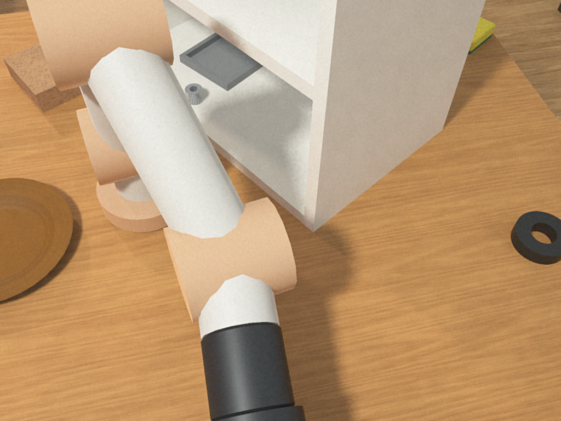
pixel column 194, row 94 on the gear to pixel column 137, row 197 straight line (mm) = 207
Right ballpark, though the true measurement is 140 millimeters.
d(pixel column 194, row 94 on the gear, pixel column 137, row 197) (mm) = 140
